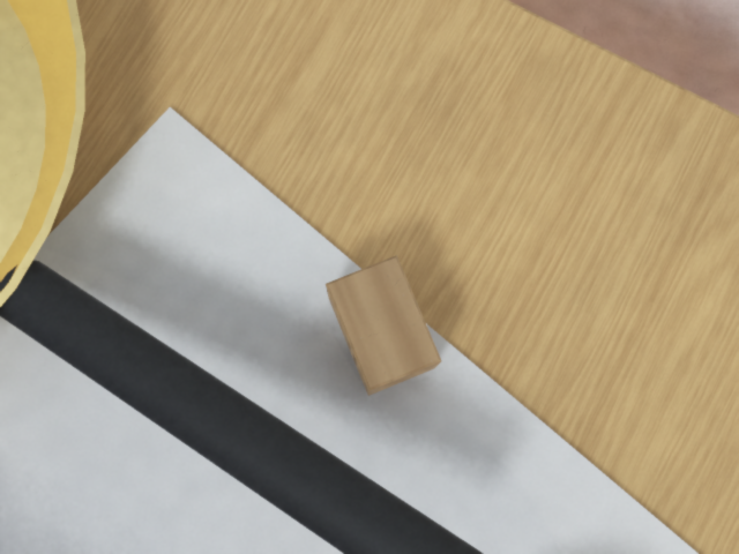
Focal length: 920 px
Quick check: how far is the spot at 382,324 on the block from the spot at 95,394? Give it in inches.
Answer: Roughly 4.3 inches
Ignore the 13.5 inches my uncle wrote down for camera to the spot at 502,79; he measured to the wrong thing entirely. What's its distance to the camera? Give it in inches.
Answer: Roughly 14 inches
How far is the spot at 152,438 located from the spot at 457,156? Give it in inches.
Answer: Roughly 6 inches
